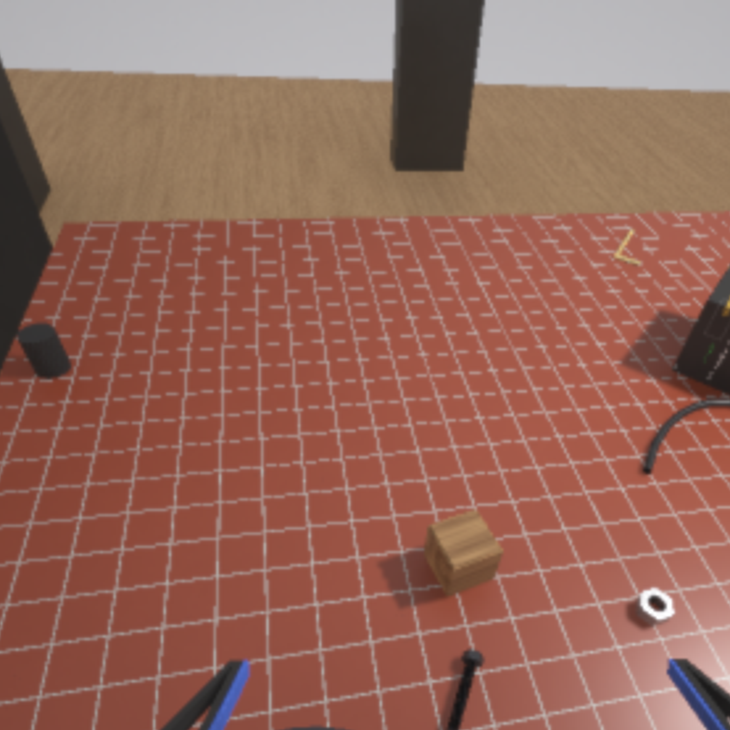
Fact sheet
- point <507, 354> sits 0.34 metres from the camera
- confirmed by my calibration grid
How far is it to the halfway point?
0.17 metres.
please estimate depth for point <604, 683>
0.187 metres.
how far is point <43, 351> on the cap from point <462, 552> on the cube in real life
0.231 metres.
